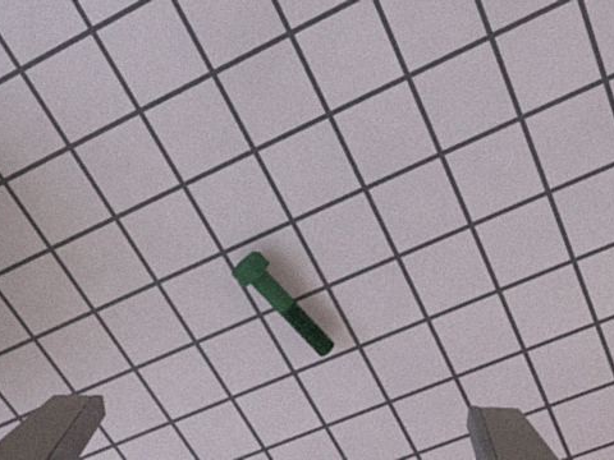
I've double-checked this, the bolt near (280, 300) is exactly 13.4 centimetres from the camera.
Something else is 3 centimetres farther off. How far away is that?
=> 16.4 centimetres
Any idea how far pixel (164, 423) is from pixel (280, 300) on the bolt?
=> ~5.3 centimetres
